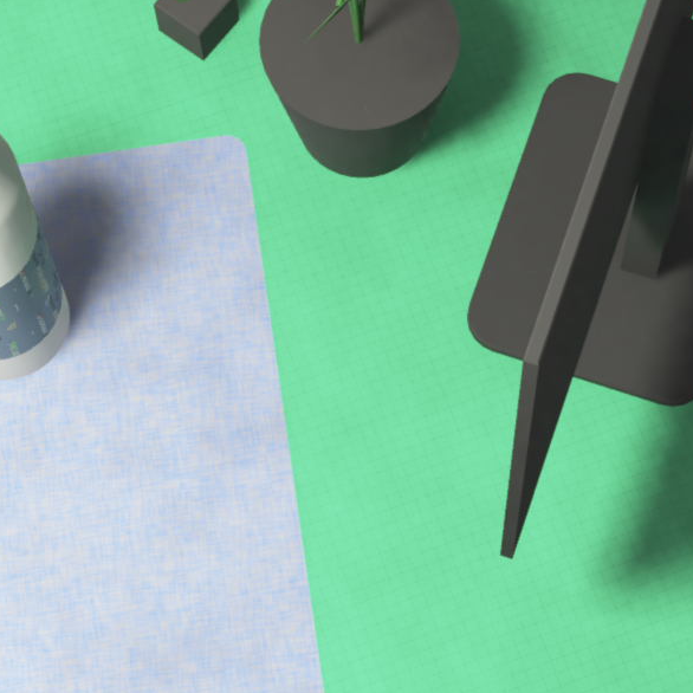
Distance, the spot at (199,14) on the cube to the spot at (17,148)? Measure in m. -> 0.16
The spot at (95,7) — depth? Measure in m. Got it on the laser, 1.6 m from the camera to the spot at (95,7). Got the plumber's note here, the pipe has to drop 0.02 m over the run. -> 1.6
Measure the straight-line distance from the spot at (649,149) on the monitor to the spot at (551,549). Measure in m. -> 0.26
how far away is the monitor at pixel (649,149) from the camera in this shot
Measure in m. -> 1.35
